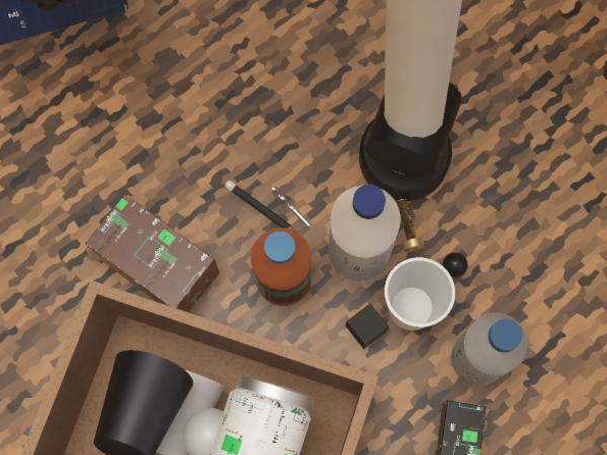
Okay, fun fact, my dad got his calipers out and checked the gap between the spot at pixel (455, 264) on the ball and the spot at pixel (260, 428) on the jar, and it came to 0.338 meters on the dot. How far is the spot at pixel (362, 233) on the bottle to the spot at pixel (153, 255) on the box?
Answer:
The 3D distance between the spot at pixel (362, 233) on the bottle and the spot at pixel (153, 255) on the box comes to 0.263 meters.
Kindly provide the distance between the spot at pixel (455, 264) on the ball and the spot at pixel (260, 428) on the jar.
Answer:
The straight-line distance between the spot at pixel (455, 264) on the ball and the spot at pixel (260, 428) on the jar is 0.338 meters.
